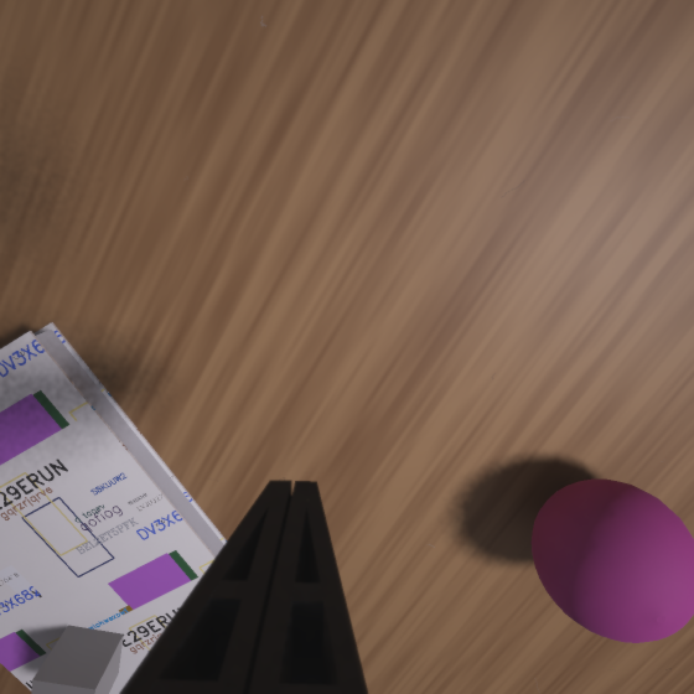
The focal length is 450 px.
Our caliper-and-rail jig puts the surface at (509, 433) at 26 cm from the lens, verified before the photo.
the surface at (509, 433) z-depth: 26 cm
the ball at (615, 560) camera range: 20.6 cm
